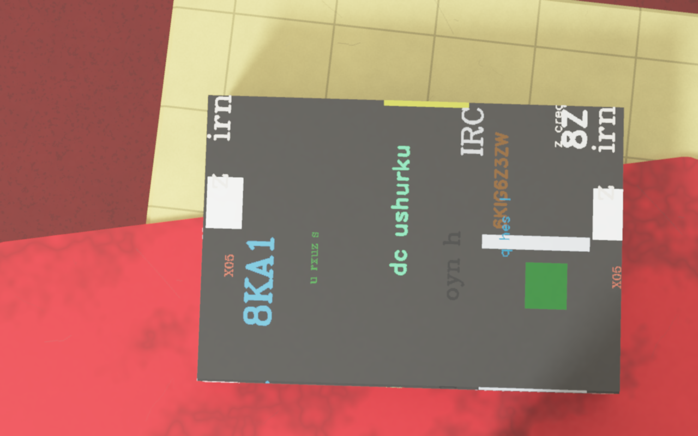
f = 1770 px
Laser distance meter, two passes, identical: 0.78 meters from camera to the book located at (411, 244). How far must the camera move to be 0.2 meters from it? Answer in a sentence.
Going by the figure you gave, it's 0.58 meters.
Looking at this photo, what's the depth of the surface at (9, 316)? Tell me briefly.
0.81 meters.
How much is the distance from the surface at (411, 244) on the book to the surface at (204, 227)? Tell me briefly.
0.092 meters
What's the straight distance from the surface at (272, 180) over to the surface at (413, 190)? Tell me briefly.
0.062 meters
